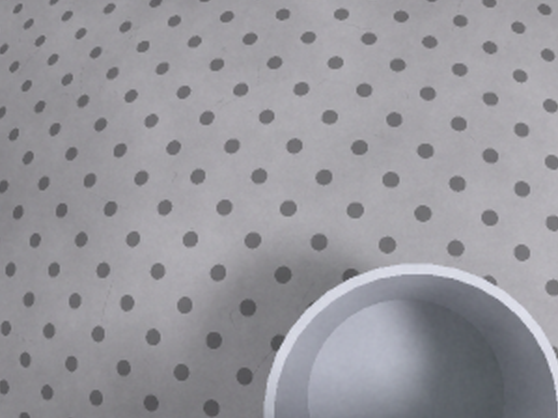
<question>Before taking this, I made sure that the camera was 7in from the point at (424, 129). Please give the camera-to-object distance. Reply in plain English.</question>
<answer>You said it's 7in.</answer>
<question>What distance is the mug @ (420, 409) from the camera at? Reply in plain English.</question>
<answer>That's 5.9in.</answer>
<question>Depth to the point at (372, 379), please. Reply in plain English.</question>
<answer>That's 6.2in.</answer>
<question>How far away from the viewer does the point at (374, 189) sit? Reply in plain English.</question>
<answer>6.9in.</answer>
